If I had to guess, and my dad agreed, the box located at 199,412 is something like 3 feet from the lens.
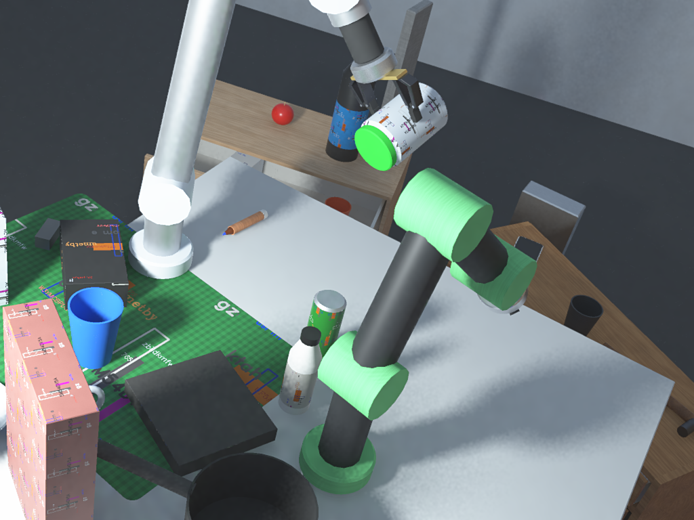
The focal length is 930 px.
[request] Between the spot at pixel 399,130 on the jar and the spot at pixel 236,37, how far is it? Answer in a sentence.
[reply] Measured point to point, the spot at pixel 399,130 on the jar and the spot at pixel 236,37 are 10.1 feet apart.
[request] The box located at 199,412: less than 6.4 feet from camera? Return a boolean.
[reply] True
